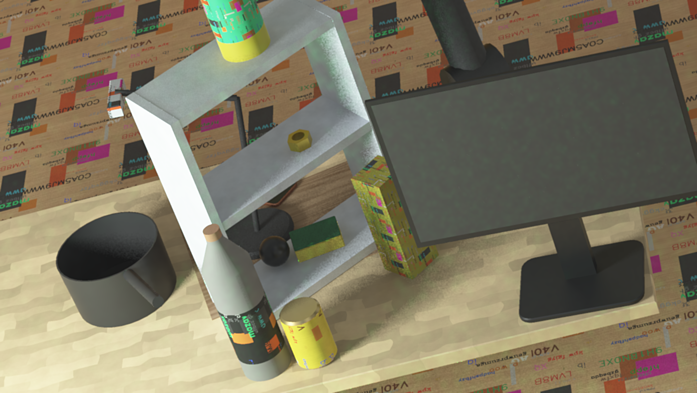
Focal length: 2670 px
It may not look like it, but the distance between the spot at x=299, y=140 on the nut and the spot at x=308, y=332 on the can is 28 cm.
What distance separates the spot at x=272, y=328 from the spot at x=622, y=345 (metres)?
I get 0.82 meters.
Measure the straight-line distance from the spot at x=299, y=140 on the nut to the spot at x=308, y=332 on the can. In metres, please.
That's given as 0.28 meters.
